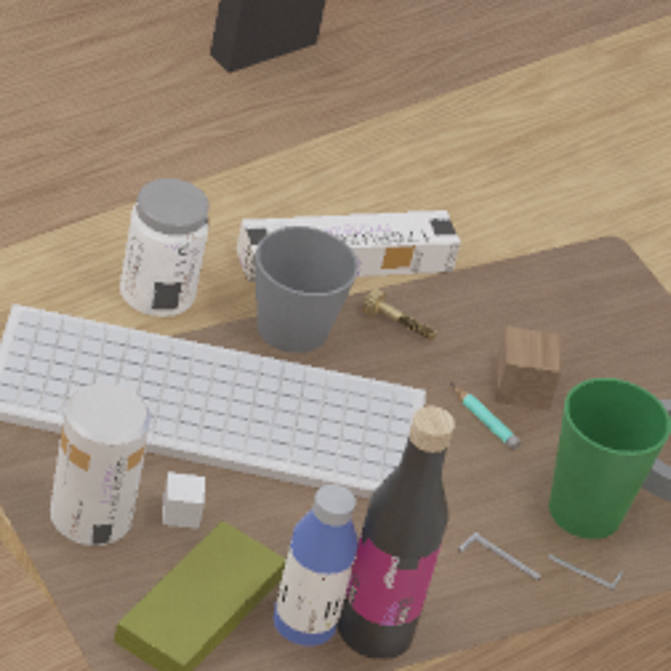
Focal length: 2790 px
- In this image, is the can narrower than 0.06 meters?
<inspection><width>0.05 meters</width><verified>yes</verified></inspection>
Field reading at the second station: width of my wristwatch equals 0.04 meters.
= yes
